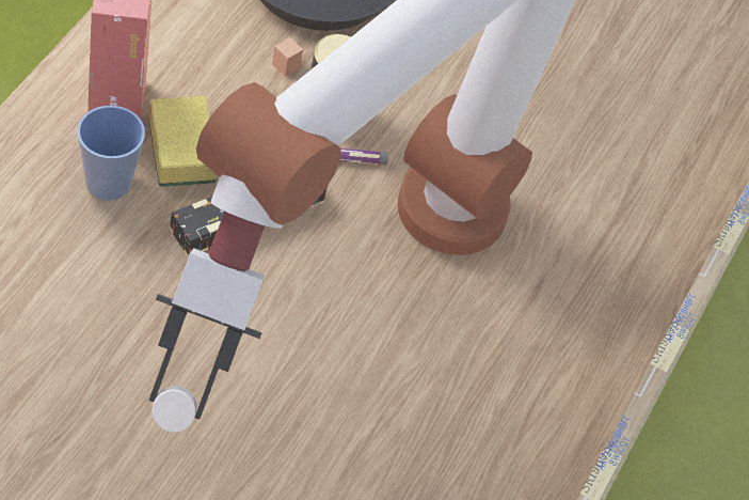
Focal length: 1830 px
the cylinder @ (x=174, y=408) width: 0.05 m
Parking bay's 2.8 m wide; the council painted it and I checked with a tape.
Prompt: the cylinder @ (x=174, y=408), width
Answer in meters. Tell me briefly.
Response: In reality, the cylinder @ (x=174, y=408) is 0.05 m wide.

